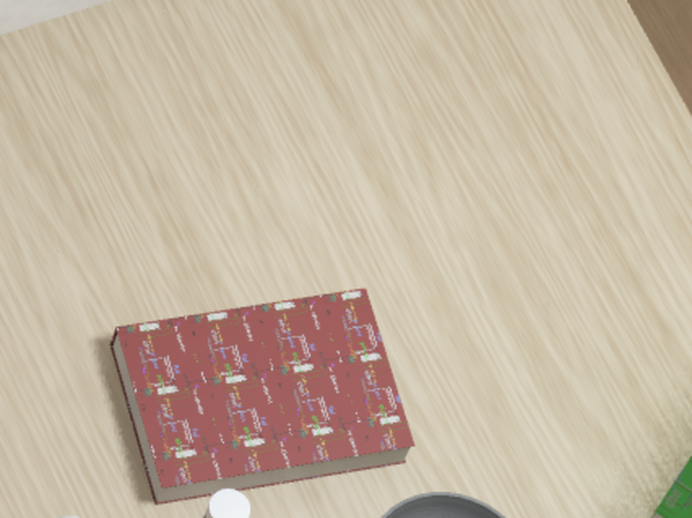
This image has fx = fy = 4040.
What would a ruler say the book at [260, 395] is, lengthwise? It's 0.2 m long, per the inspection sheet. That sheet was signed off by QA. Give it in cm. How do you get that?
Physical size ≈ 20.0 cm (as stated)
So the length is 20.0 cm.
